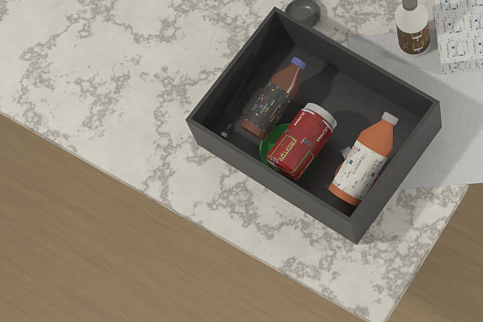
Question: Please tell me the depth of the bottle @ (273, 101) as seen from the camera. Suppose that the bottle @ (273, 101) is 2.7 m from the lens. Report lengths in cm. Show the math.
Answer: Depth ≈ 270.0 cm, as given
There's nothing to calculate: the depth is 270.0 cm.
